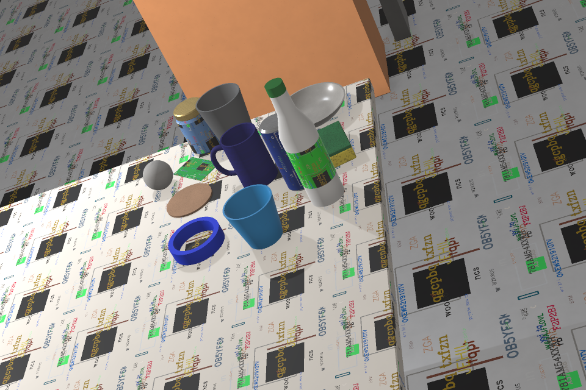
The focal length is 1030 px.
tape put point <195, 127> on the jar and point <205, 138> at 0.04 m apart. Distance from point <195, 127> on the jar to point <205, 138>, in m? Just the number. 0.04
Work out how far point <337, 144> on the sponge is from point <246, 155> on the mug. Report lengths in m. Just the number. 0.2
